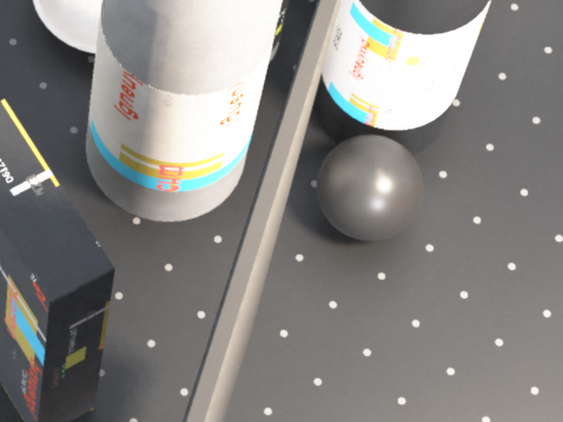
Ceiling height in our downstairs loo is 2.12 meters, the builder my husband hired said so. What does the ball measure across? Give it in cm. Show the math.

Depth ≈ 151.9 cm
Edges: (332, 150), (406, 224)
Span in the image = √((406 - 332)² + (224 - 150)²) = 105 px
Focal length ≈ 2860 px
Physical span = depth × span in the image / focal length = 151.9 × 105 / 2860 = 5.6 cm
